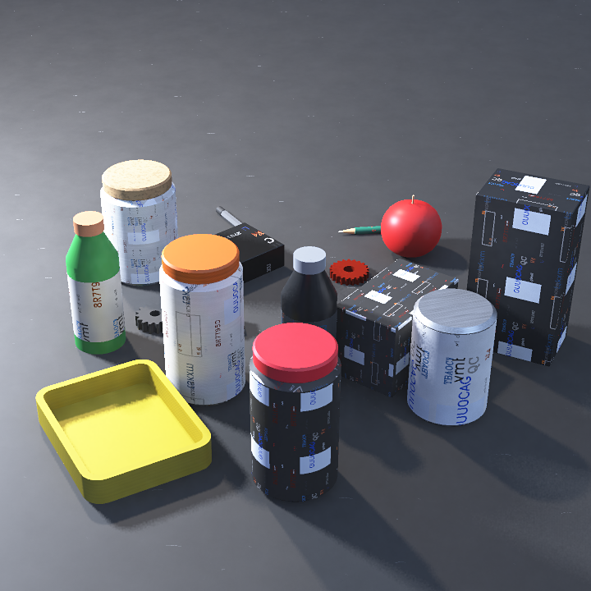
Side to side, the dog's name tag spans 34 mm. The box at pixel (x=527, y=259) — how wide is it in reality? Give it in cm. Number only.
10.2
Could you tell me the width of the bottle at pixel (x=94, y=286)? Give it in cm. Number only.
5.2
